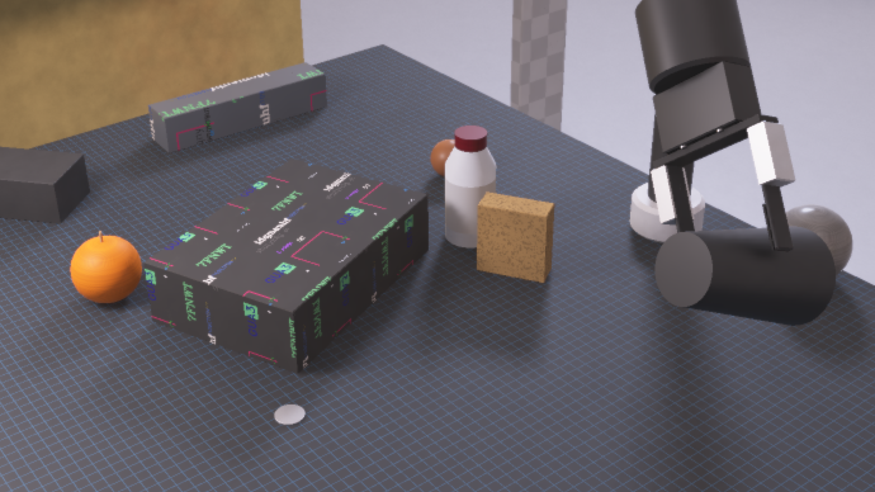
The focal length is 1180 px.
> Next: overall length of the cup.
128 mm
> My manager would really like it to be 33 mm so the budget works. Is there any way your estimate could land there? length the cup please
128 mm
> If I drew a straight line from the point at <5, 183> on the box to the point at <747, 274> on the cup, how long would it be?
729 mm
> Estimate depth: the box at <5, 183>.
1165 mm
